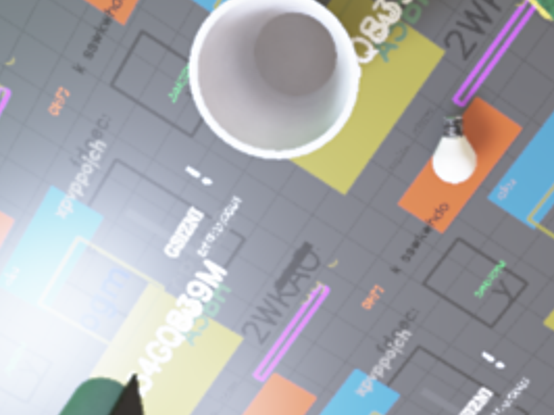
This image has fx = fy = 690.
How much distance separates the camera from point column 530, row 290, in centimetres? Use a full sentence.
The distance between the lens and point column 530, row 290 is 42.7 centimetres.

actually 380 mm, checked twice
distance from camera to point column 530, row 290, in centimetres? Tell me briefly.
The camera depth at point column 530, row 290 is 38 centimetres.

